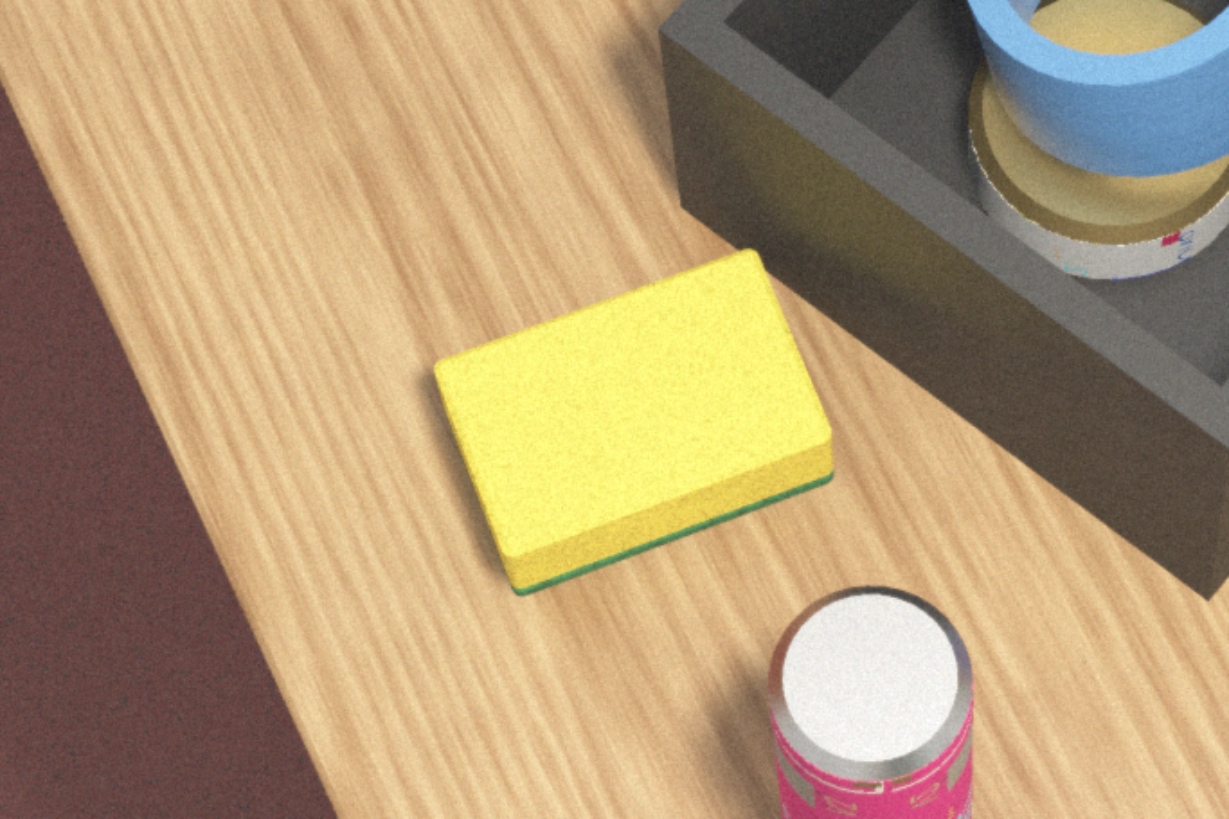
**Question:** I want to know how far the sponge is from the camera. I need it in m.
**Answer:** 1.336 meters

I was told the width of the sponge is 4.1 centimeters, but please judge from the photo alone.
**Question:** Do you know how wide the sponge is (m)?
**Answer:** 0.1 meters

